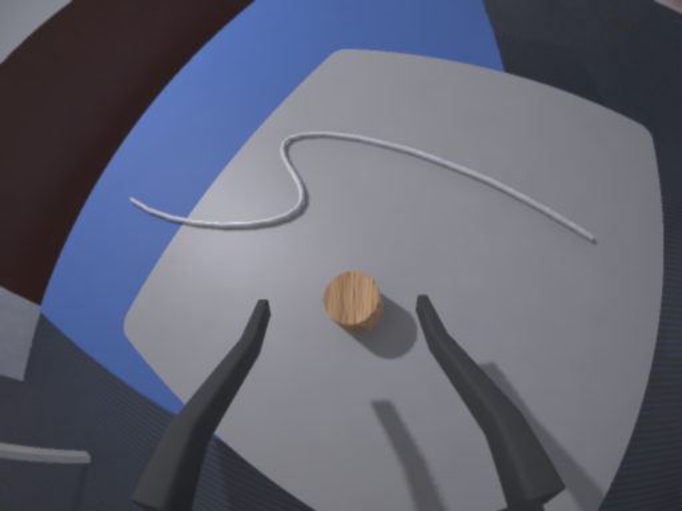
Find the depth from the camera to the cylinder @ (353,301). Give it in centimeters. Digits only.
16.3

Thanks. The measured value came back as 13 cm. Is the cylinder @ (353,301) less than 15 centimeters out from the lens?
yes

